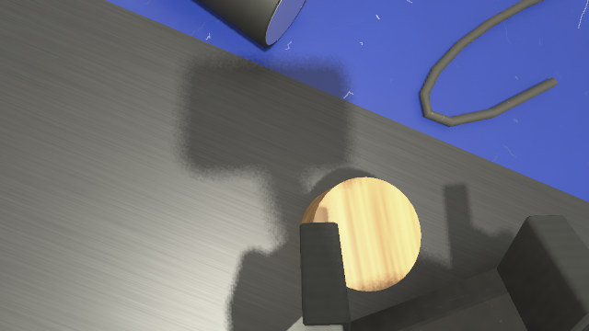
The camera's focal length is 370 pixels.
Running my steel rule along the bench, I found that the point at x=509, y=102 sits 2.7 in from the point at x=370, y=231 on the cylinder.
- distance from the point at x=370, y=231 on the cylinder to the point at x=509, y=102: 2.7 in
